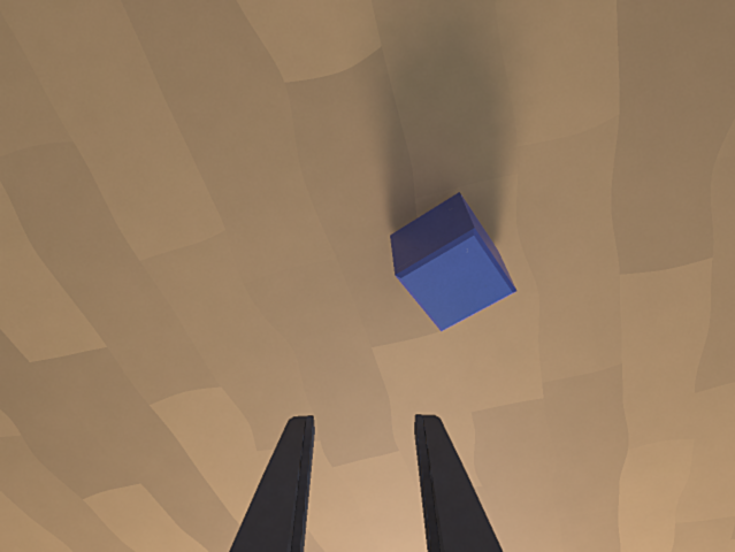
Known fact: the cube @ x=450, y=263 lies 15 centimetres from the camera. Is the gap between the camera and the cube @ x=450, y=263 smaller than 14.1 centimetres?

Nope.

